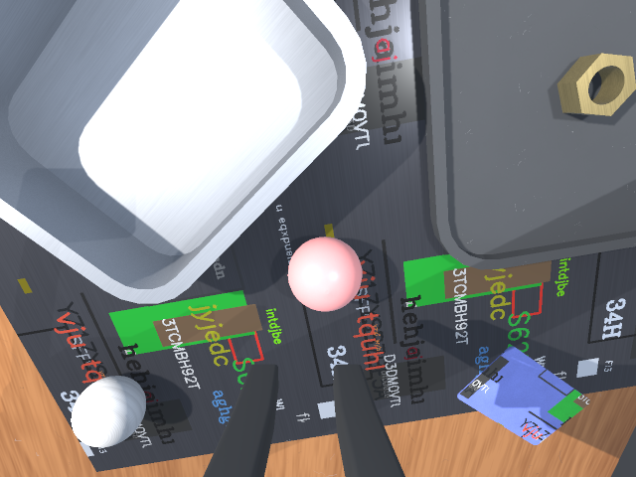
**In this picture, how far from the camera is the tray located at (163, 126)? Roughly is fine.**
Roughly 18cm

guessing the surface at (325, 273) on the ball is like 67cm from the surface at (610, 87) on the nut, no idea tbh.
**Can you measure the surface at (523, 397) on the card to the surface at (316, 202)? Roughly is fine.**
Roughly 21cm

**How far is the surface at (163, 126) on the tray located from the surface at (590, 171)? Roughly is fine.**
Roughly 23cm

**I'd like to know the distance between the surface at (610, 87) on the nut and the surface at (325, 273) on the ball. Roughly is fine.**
Roughly 17cm

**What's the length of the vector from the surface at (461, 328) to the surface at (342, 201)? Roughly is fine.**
Roughly 12cm

